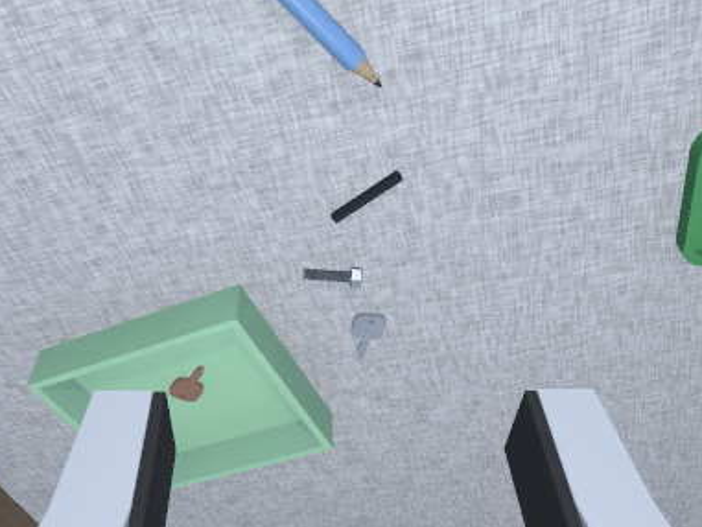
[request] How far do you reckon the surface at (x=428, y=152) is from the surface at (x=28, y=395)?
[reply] ~36.4 centimeters
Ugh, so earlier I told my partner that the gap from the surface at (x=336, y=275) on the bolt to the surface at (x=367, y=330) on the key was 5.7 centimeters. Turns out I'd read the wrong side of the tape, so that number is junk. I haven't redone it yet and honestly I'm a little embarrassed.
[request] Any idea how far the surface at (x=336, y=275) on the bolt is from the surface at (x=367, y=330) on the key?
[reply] ~6.2 centimeters
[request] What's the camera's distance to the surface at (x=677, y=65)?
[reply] ~35.9 centimeters
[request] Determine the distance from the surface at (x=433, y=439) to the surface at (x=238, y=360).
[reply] ~18.7 centimeters
